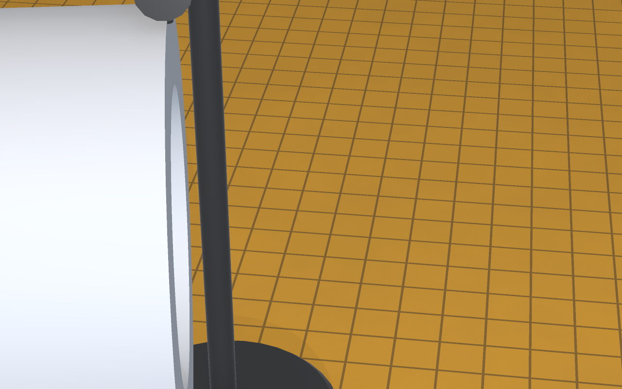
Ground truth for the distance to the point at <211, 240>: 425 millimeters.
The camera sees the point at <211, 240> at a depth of 425 millimeters.
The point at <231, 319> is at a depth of 444 millimeters.
